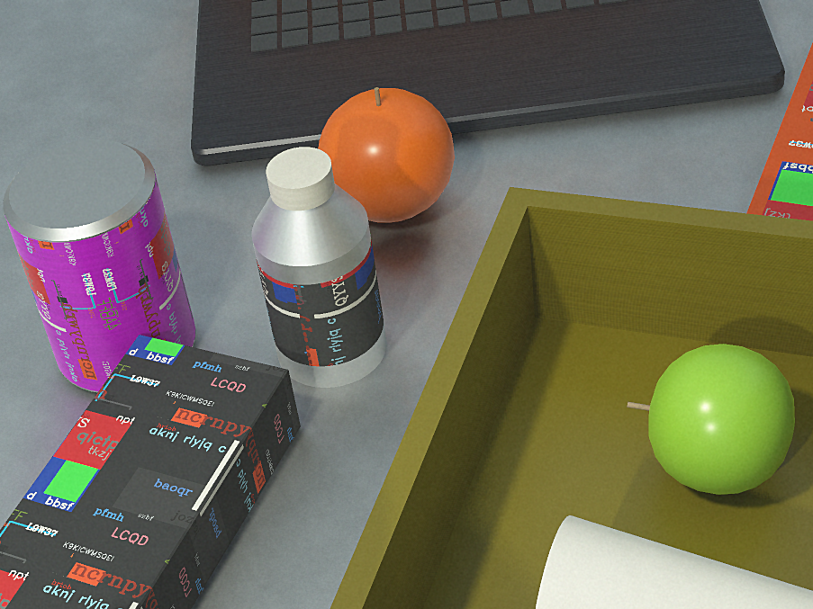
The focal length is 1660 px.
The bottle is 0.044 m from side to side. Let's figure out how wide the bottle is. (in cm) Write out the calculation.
Real size ≈ 4.4 cm, as given
There's nothing to calculate: the width is 4.4 cm.
